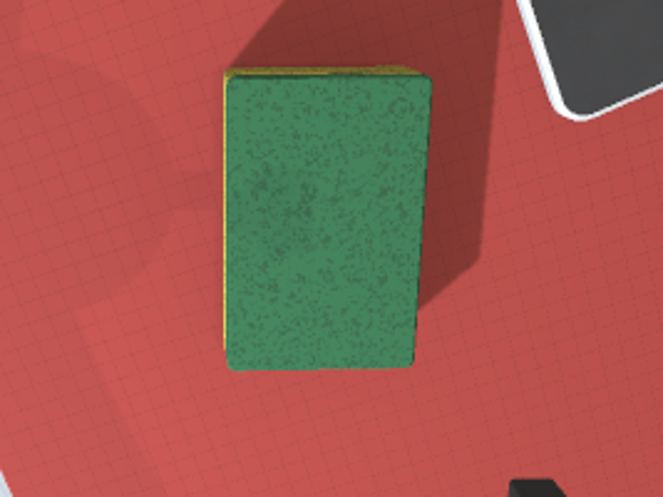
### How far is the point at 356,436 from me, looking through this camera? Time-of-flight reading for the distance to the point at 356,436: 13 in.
13 in

